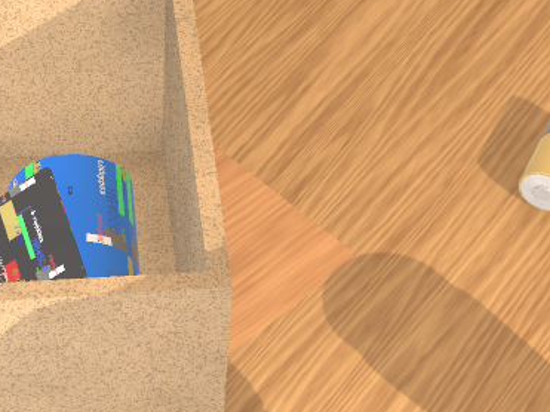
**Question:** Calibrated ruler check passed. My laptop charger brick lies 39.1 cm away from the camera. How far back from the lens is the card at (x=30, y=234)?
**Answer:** 105.9 cm

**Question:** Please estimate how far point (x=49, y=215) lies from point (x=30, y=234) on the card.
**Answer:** 1.5 cm

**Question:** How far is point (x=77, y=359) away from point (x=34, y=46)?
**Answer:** 25 cm

